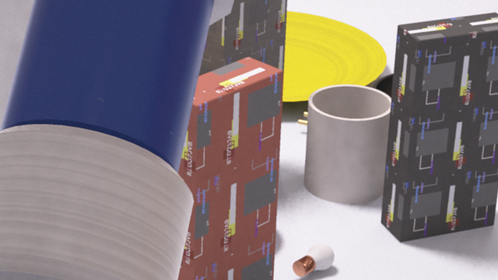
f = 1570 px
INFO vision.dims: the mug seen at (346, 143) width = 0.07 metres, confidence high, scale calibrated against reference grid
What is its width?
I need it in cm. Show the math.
Real size ≈ 7.0 cm (your figure)
So the width is 7.0 cm.
